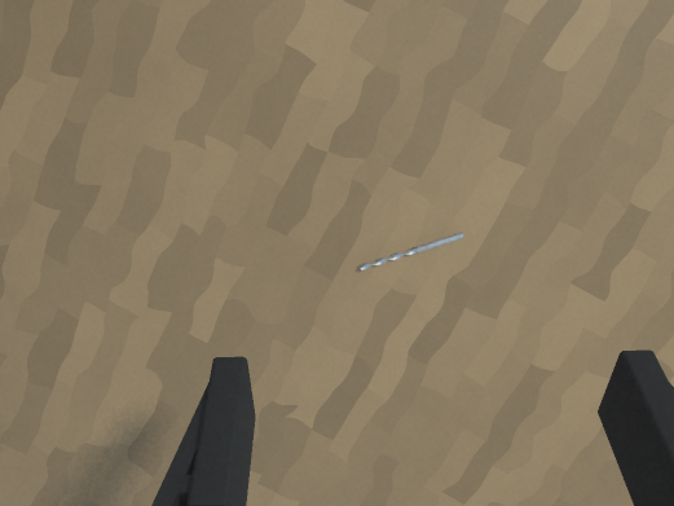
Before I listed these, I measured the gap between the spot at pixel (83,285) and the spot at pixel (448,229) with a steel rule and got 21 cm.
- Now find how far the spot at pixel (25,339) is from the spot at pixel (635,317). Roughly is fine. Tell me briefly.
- I get 35 cm.
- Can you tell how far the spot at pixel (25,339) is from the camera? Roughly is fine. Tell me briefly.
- Depth: 39 cm.
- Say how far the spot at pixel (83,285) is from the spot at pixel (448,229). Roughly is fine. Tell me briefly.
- It's 21 cm.
